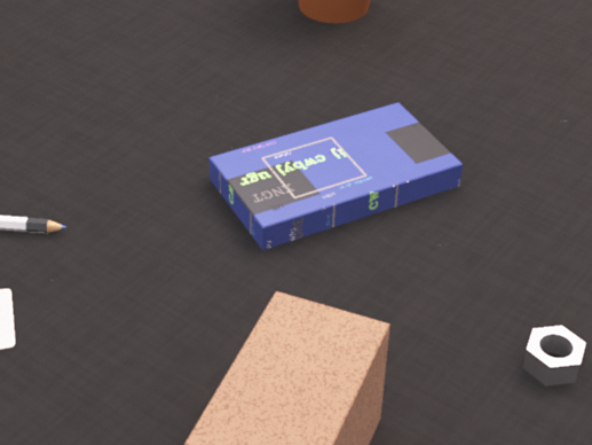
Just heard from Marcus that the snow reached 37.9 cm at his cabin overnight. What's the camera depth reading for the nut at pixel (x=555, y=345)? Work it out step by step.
True size ≈ 3.2 cm
Edges: (527, 348), (580, 362)
Size in the image = √((580 - 527)² + (362 - 348)²) = 55 px
Focal length ≈ 1120 px
Depth = focal length × true size / size in the image = 1120 × 3.2 / 55 = 65.2 cm
